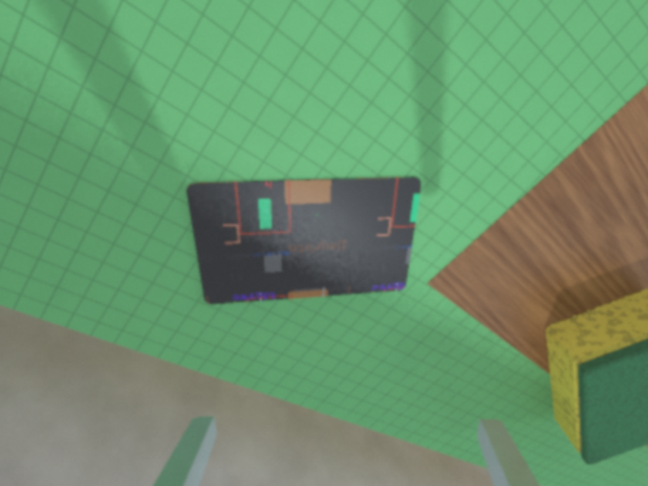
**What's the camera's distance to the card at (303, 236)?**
159 millimetres

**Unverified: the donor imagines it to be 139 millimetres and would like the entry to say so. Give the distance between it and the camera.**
159 millimetres

